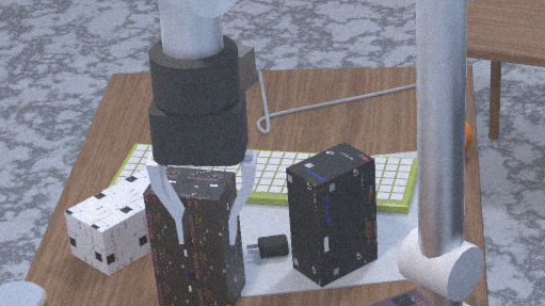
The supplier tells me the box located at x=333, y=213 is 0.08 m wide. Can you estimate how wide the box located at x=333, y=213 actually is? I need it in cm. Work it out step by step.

True size = 8.0 cm (your figure)
There's nothing to calculate: the width is 8.0 cm.
